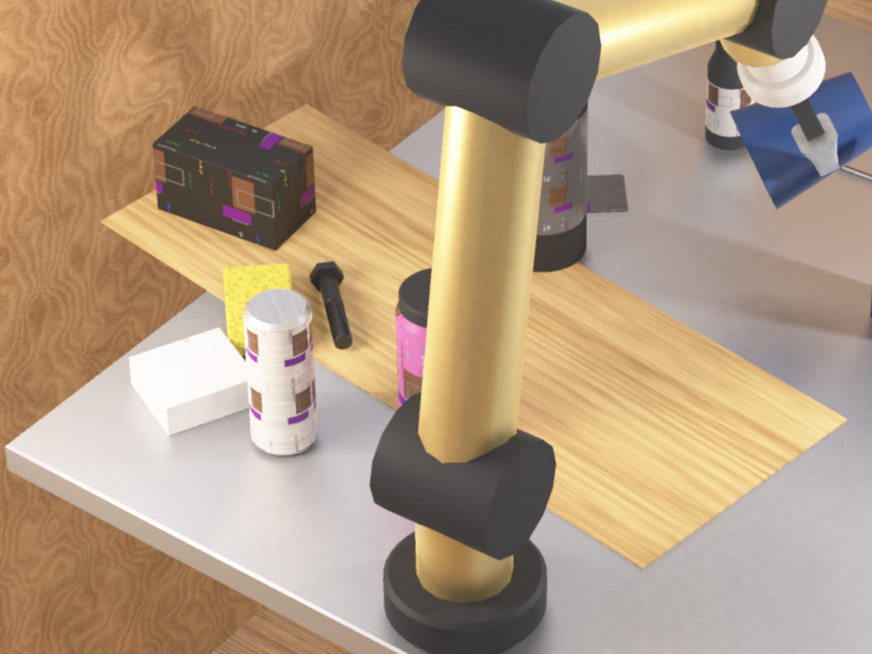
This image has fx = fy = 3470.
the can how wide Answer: 0.05 m
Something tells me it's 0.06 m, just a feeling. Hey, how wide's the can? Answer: 0.05 m
